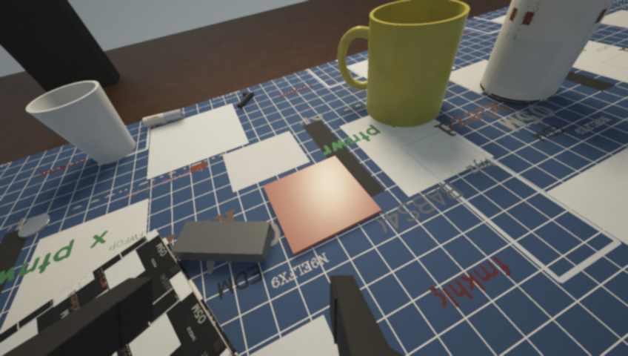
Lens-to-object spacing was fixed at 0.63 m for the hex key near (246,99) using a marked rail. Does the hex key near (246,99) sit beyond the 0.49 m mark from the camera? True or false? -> true
